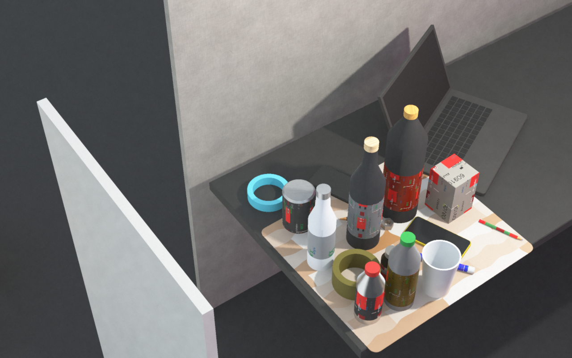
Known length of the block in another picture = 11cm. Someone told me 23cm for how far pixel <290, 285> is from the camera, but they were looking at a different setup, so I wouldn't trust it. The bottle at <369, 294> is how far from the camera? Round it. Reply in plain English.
About 181cm.
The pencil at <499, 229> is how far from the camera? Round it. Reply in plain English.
206cm.
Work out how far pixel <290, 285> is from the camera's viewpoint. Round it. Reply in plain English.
I'd estimate 276cm.
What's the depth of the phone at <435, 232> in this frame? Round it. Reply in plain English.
205cm.
